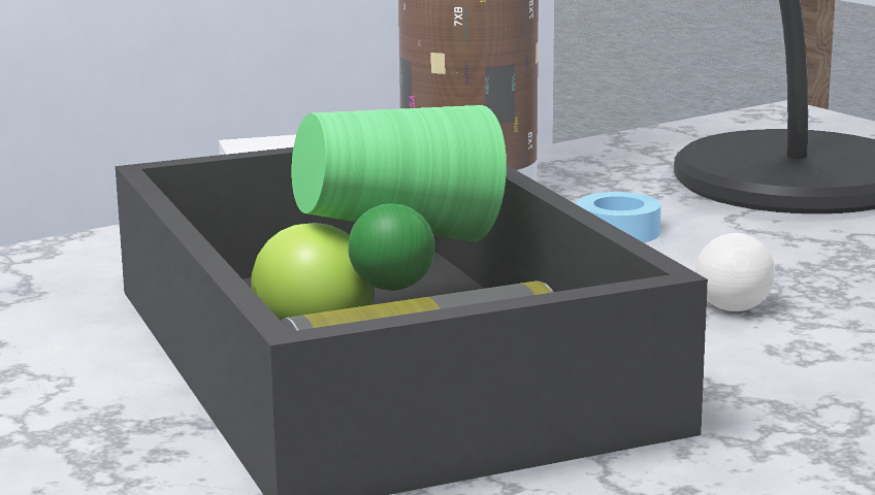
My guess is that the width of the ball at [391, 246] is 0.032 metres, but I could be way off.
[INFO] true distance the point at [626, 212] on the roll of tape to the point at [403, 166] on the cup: 0.244 metres
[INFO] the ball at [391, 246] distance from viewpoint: 0.789 metres
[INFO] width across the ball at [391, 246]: 0.042 metres
